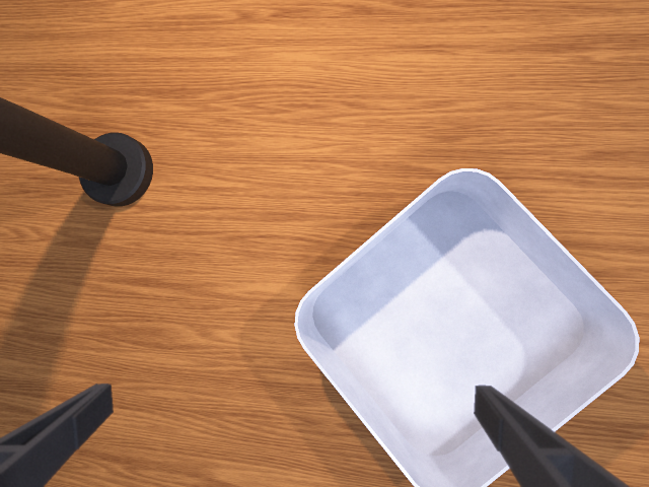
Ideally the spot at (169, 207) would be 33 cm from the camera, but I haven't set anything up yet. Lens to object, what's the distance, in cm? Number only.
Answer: 49.9
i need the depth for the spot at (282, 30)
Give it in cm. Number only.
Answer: 49.8
